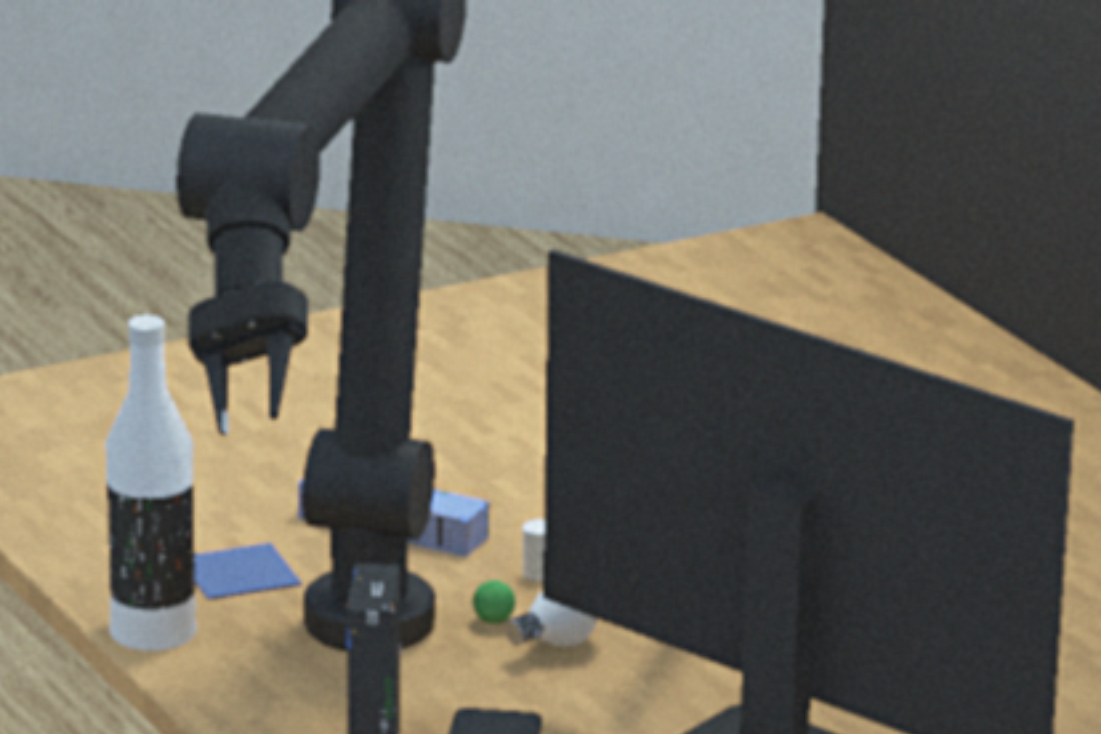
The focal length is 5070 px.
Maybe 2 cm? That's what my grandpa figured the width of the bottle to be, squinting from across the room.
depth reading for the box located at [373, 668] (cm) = 428
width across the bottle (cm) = 7
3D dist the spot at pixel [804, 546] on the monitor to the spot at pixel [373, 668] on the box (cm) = 38
